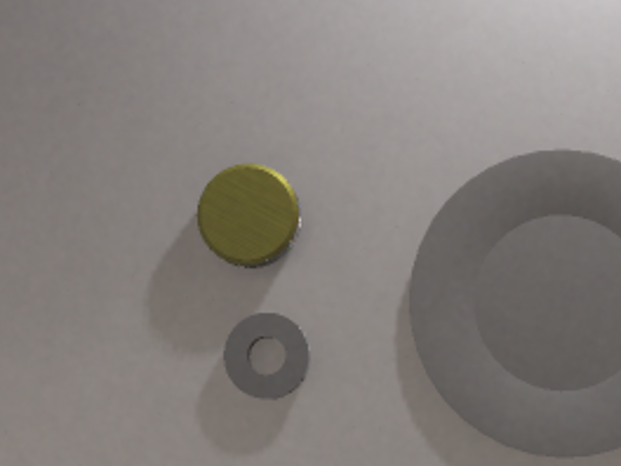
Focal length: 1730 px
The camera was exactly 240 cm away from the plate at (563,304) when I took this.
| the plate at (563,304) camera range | 240 cm |
